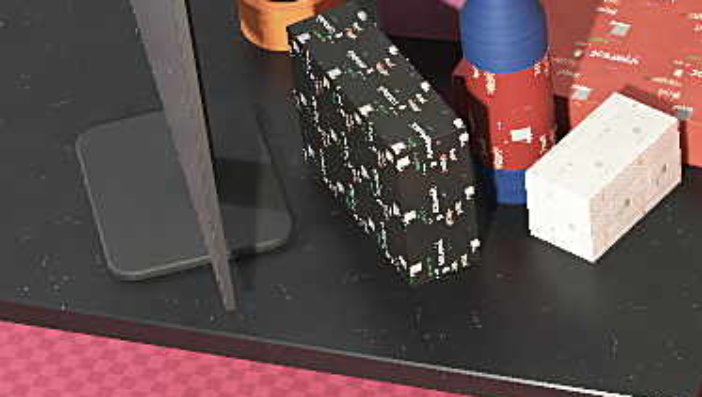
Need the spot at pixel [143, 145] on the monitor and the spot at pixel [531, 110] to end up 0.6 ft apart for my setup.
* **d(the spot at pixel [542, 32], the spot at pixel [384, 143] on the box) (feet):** 0.6
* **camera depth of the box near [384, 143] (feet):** 9.7
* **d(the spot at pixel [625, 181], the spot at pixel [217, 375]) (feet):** 3.1
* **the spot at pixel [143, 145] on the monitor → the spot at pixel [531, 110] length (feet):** 1.3
